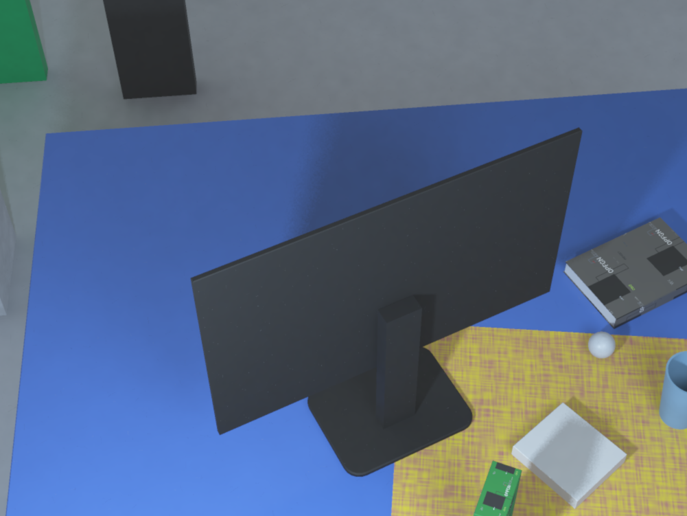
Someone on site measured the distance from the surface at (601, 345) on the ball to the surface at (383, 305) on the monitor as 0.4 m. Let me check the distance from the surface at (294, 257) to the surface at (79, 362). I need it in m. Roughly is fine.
approximately 0.6 m
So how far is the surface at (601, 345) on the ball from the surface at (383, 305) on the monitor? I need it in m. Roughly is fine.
0.4 m
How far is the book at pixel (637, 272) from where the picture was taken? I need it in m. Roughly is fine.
approximately 1.7 m
